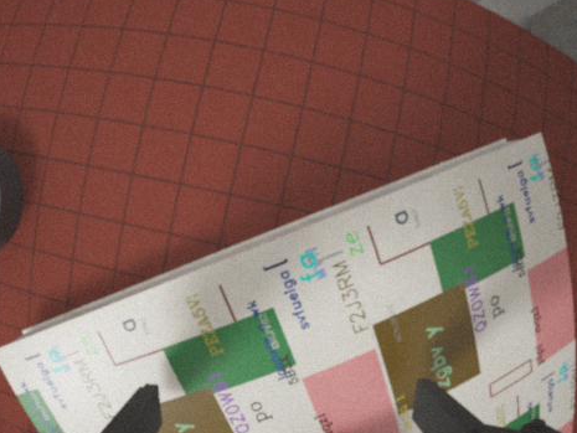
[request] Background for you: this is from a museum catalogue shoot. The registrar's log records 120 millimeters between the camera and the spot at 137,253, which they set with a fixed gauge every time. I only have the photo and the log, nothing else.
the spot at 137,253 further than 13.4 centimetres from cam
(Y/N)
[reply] N
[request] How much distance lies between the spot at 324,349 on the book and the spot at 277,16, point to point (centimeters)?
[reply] roughly 10.9 centimetres
